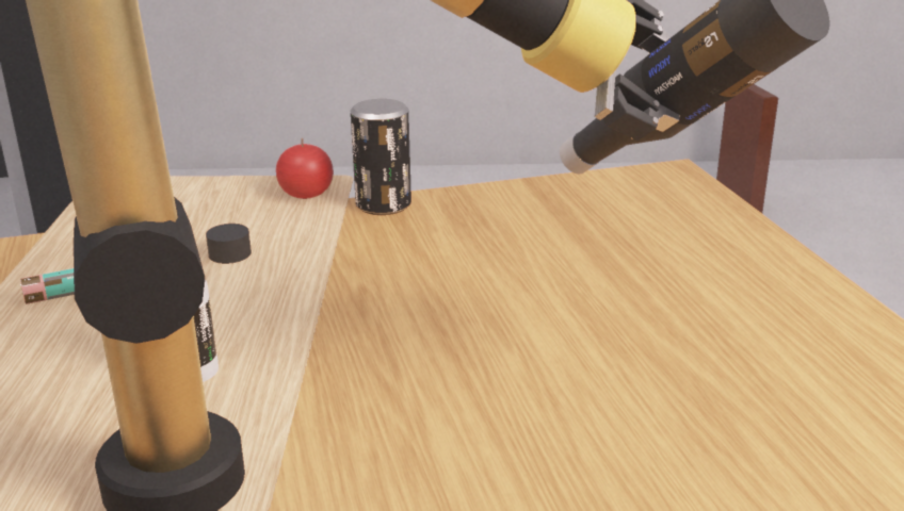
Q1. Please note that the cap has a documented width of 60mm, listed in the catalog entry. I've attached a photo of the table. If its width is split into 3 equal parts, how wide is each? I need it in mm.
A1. 20mm

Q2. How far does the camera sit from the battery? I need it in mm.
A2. around 1340mm

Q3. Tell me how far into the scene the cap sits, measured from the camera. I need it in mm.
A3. around 1437mm

